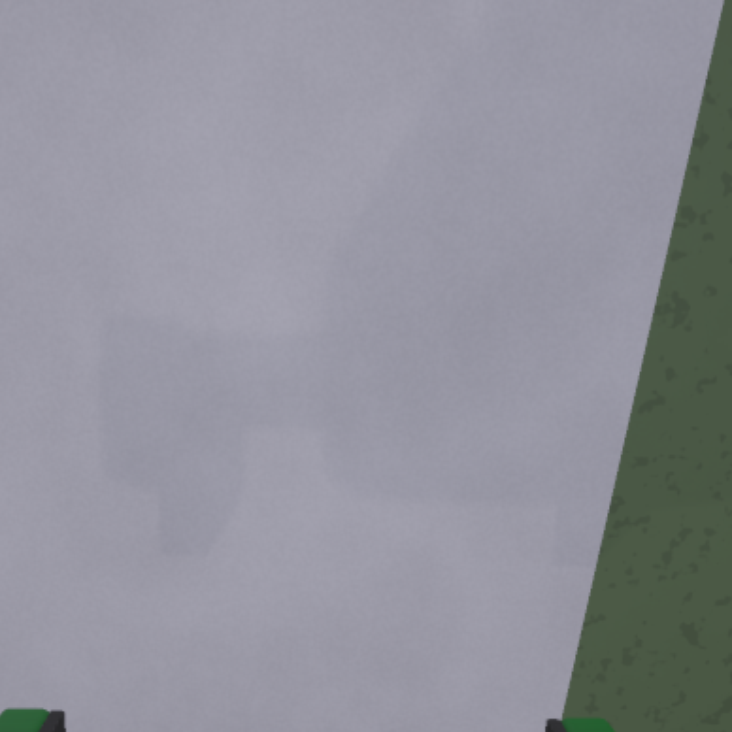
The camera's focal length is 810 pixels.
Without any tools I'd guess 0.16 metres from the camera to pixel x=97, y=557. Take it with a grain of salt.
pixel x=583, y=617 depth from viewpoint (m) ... 0.149
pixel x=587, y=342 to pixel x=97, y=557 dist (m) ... 0.095
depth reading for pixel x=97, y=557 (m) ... 0.142
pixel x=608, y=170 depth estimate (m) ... 0.137
